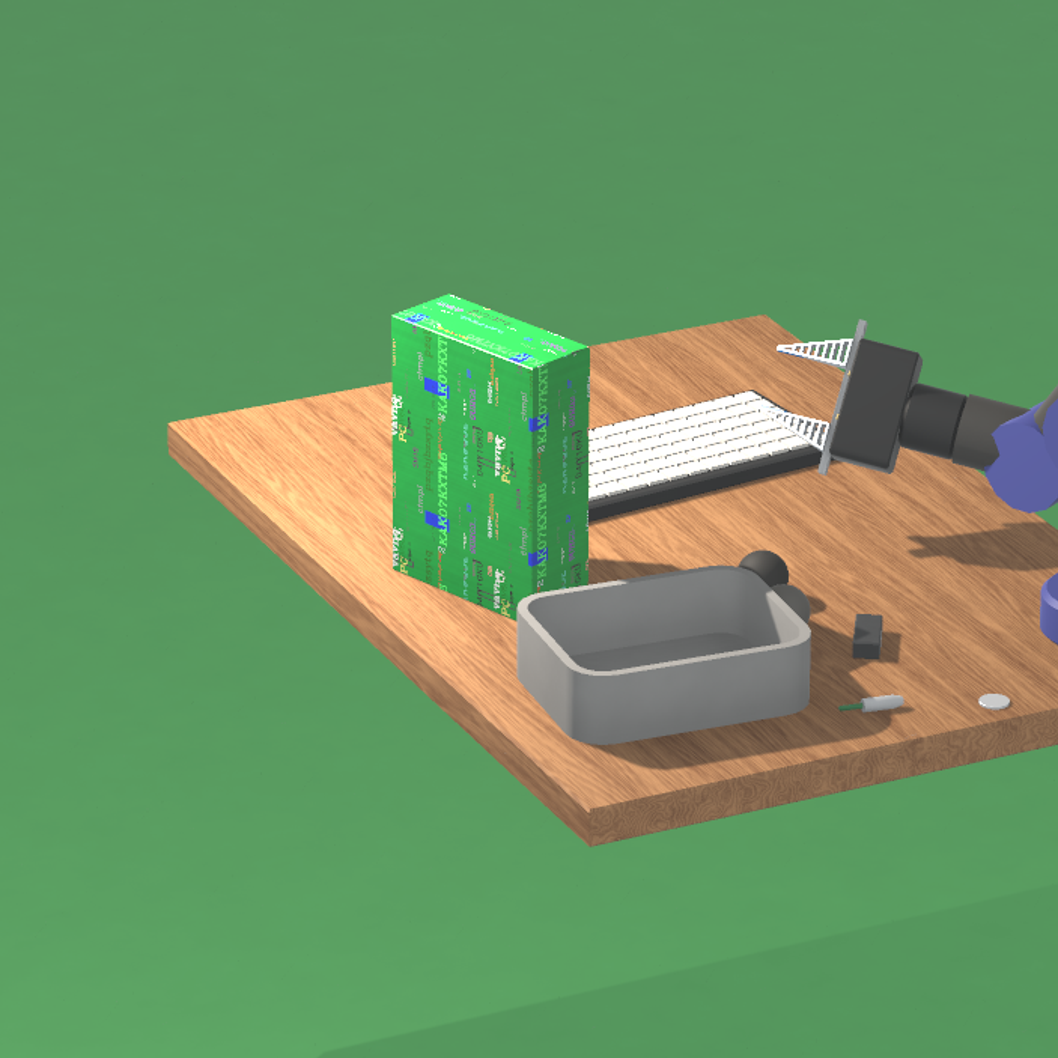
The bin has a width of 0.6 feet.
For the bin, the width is 0.6 feet.
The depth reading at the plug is 12.4 feet.
